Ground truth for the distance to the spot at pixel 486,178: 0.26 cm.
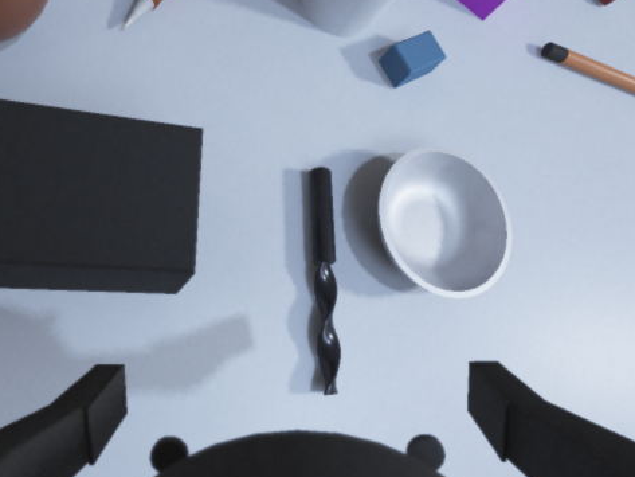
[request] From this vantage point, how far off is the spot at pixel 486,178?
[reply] It looks closer to 0.255 meters, so I'd double-check that 0.26 cm.
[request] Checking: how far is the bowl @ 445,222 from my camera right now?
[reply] Maybe 0.262 meters.
